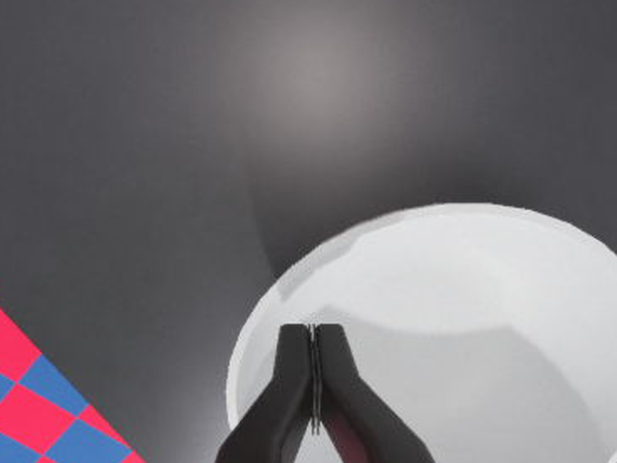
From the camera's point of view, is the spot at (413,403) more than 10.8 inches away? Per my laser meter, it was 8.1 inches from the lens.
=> No.
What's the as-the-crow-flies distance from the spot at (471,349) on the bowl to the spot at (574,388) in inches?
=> 1.4 inches.
